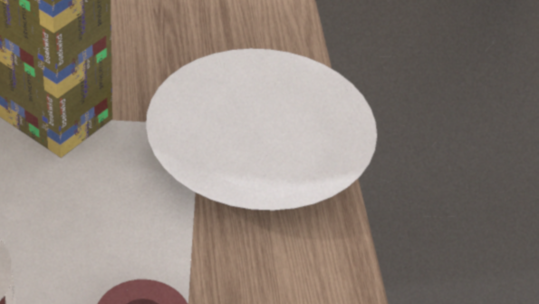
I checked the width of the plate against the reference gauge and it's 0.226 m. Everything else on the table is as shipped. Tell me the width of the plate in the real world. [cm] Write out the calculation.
Real size: about 22.6 cm (as stated)
There's nothing to calculate: the width is 22.6 cm.
